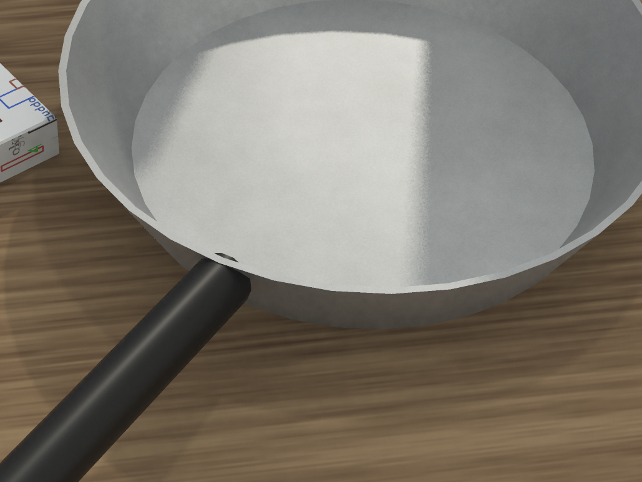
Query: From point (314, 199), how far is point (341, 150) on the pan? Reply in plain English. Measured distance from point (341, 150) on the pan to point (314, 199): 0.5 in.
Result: The segment joining point (341, 150) on the pan and point (314, 199) has a length of 0.5 in.
